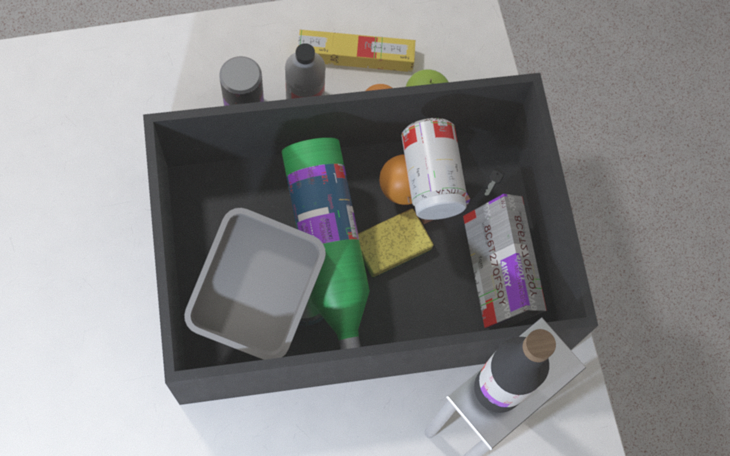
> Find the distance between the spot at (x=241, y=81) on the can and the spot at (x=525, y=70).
Approx. 108.6 centimeters.
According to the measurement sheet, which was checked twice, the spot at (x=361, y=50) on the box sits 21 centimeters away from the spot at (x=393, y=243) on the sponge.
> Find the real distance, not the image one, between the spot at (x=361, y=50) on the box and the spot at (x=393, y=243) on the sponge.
21 centimeters.
